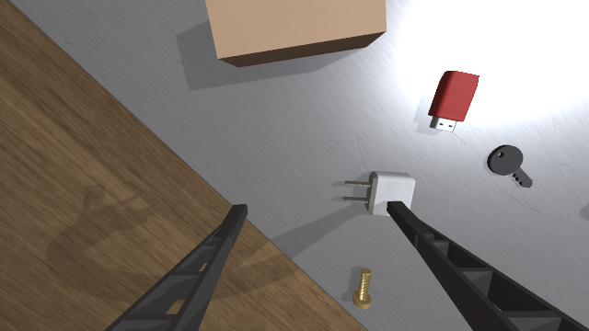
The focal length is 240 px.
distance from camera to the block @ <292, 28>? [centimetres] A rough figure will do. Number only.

12

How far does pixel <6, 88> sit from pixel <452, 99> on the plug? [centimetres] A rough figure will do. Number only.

147

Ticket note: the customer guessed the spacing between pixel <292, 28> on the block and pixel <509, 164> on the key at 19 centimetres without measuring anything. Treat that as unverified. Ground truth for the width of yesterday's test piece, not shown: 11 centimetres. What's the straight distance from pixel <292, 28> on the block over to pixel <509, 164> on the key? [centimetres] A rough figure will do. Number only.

18

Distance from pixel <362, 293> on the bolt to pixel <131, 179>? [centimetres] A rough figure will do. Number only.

112

